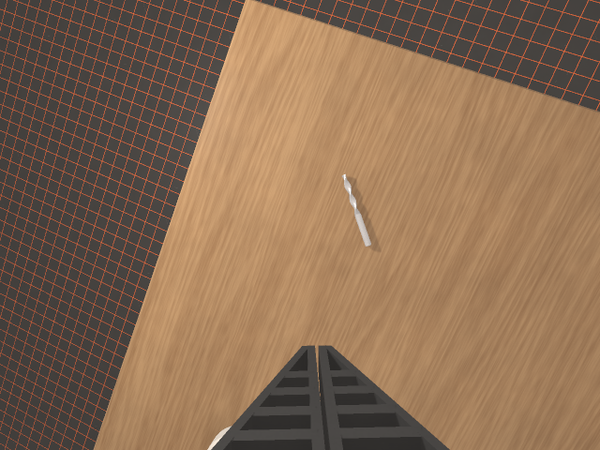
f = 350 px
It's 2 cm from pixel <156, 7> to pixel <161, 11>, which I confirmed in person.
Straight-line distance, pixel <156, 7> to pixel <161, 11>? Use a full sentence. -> A straight line from pixel <156, 7> to pixel <161, 11> would be 2 cm long.
